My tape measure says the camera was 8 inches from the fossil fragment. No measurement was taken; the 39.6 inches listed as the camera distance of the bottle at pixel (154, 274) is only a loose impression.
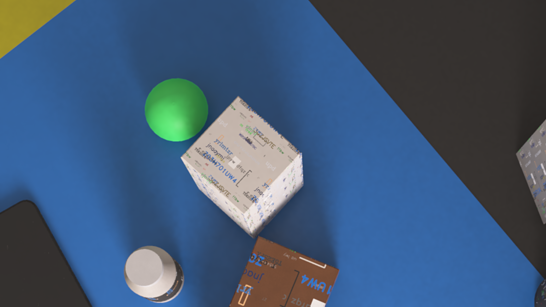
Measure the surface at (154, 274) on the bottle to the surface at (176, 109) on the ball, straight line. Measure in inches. 6.6 inches
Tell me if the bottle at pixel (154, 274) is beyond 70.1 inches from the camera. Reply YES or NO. NO
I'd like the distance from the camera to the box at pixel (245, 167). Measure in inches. 45.6 inches
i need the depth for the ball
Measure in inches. 51.4 inches
